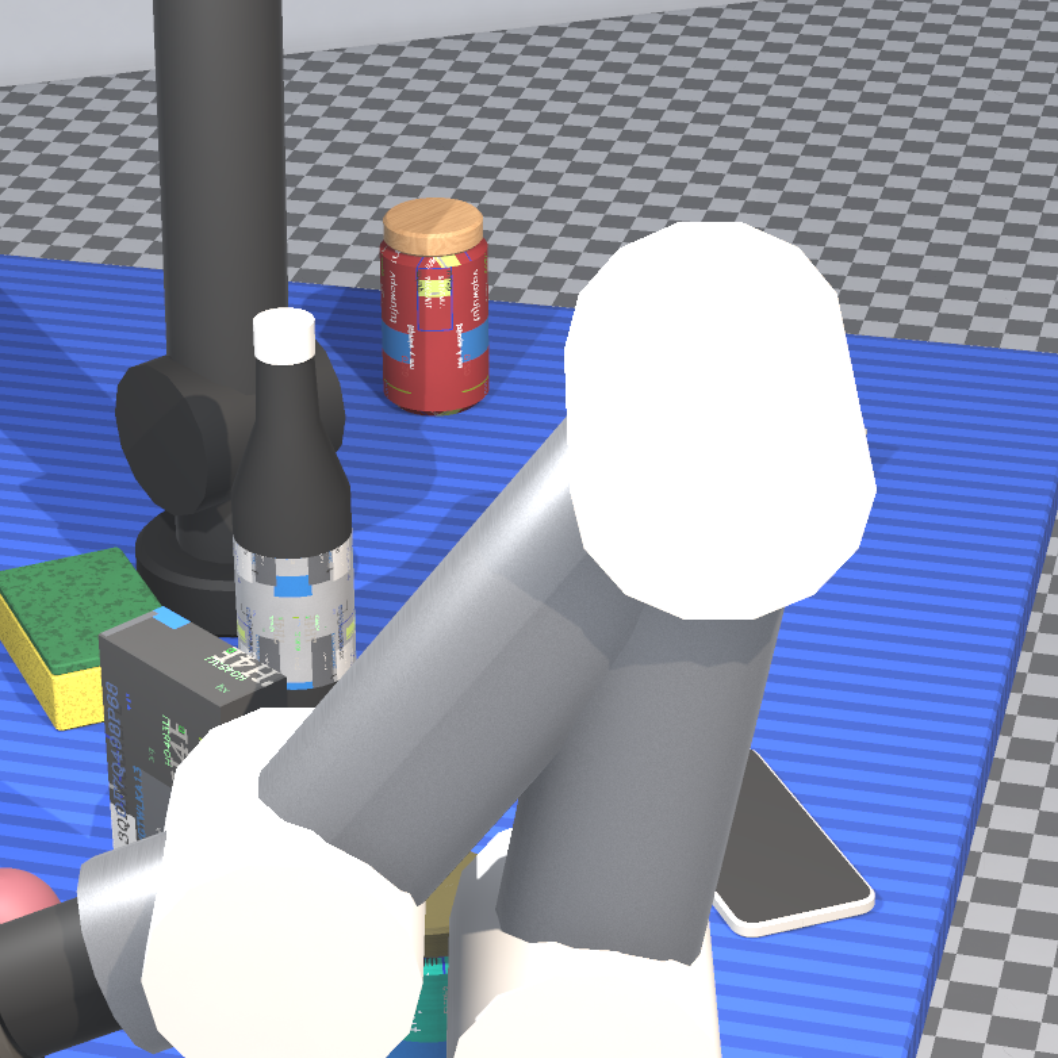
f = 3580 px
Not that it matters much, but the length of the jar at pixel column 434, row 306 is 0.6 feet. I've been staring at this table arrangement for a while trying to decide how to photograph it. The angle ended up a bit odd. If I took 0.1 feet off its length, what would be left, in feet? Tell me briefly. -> That would be 0.5 feet.
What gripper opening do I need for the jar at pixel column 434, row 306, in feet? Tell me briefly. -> 0.3 feet
